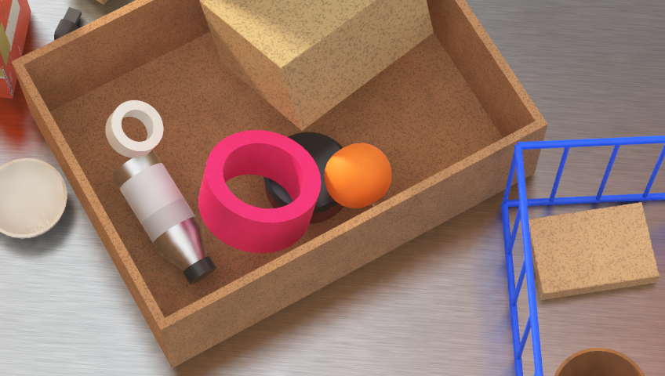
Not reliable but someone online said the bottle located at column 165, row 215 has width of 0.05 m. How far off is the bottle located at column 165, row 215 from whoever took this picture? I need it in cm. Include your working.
Physical span ≈ 4.7 cm
Edge pixels: (146, 231), (188, 205)
Span in pixels = sqrt((188 - 146)^2 + (231 - 205)^2) = 49 px
Focal length ≈ 1830 px
Depth = focal length * physical span / span in pixels = 1830 * 4.7 / 49 = 175.5 cm
